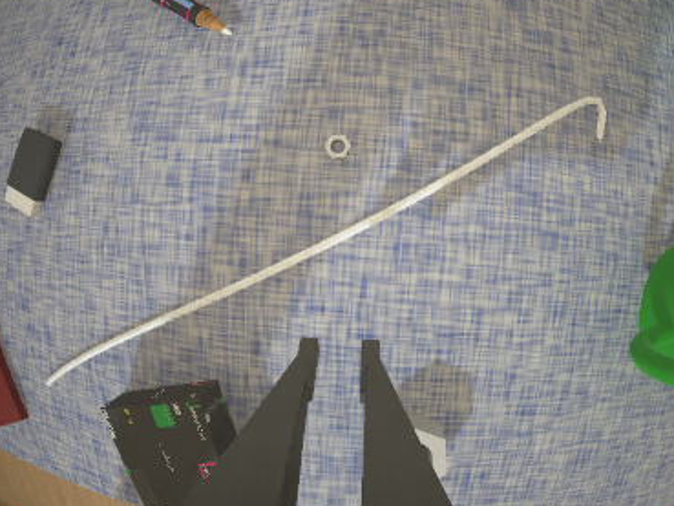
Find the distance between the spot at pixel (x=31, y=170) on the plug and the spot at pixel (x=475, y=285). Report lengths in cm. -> 23.6 centimetres.
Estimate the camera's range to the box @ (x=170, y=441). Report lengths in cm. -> 15.4 centimetres.
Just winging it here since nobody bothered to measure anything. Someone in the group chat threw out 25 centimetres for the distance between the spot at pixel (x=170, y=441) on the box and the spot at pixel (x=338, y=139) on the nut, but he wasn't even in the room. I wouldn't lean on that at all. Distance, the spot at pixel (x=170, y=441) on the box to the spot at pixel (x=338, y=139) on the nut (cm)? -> 15.2 centimetres.
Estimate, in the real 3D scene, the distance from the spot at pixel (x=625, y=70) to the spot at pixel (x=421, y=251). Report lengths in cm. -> 15 centimetres.
